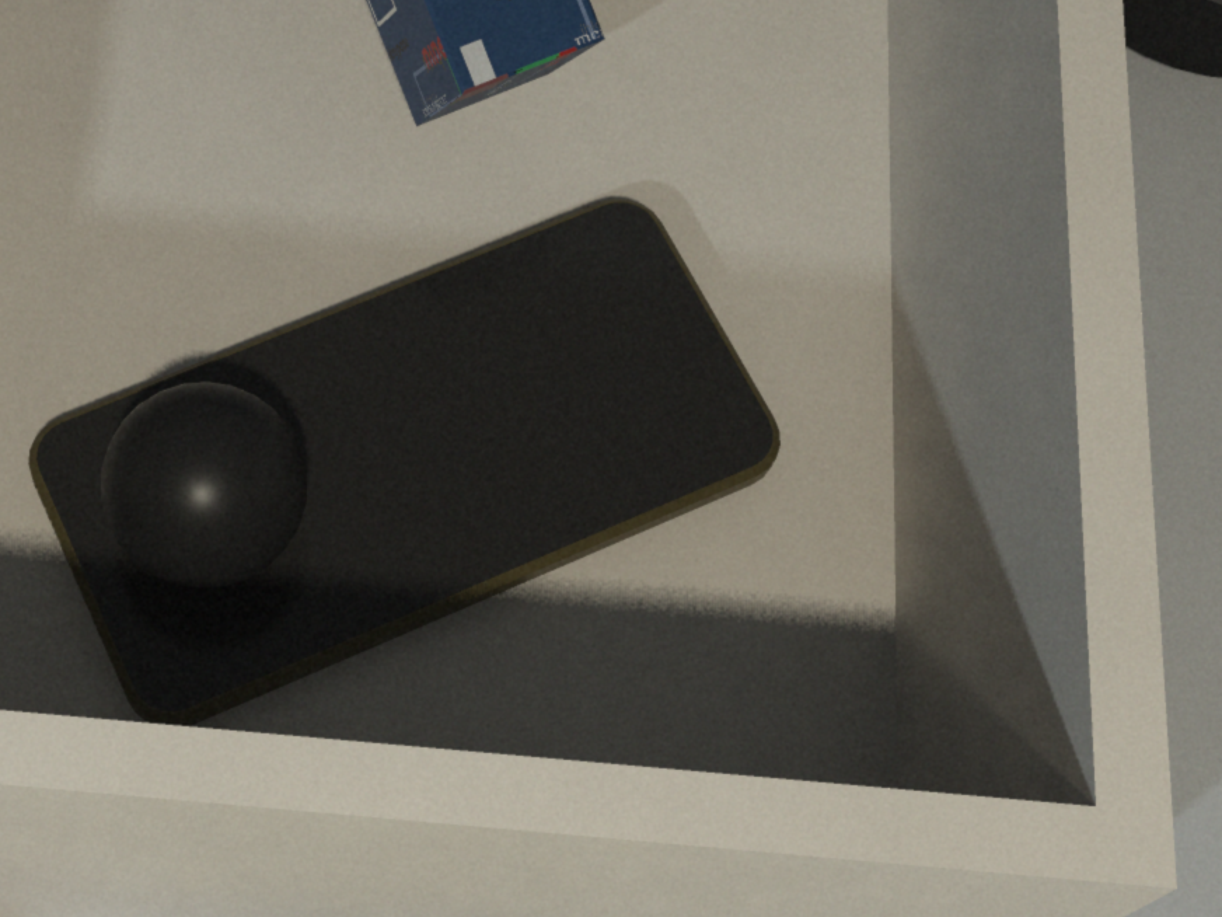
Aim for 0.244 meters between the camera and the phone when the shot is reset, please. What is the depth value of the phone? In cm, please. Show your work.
Physical size ≈ 7.5 cm
Opposite edges: (341, 306), (469, 605)
Size in pixels = √((469 - 341)² + (605 - 306)²) = 325 px
Focal length ≈ 2170 px
Depth = focal length × physical size / size in pixels = 2170 × 7.5 / 325 = 50.1 cm
